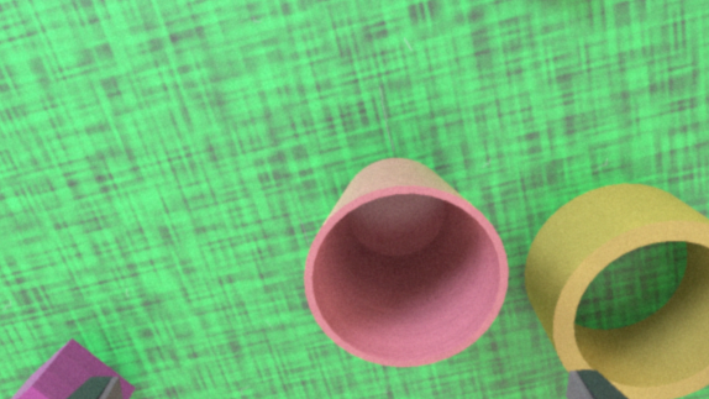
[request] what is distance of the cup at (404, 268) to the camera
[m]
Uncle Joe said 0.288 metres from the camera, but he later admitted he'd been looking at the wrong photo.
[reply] 0.278 metres
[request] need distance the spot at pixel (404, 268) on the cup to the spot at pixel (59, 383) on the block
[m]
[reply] 0.185 metres
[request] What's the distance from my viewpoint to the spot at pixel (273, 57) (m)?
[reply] 0.259 metres
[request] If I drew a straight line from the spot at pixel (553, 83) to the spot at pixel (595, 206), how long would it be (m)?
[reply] 0.062 metres
